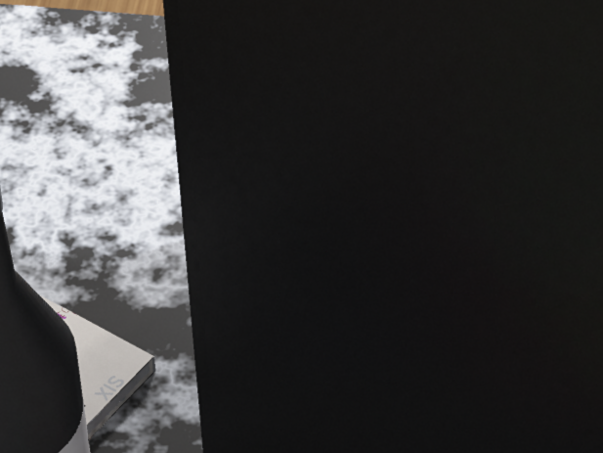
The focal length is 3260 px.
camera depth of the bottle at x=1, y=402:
1.4 meters
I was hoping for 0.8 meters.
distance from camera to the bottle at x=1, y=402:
1.4 meters
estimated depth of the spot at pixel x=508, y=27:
1.4 meters
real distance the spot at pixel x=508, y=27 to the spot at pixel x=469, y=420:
0.3 meters
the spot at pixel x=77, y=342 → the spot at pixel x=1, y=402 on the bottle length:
0.3 meters
